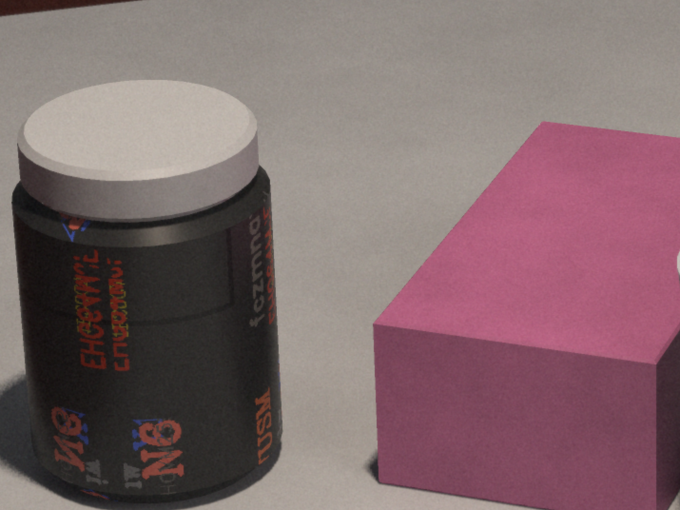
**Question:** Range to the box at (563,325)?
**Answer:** The box at (563,325) has a depth from the camera of 1003 mm.

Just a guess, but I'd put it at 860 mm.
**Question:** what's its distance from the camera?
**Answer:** The camera is separated from the box at (563,325) by 1003 mm.

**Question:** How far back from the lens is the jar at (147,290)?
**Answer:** The camera is separated from the jar at (147,290) by 991 mm.

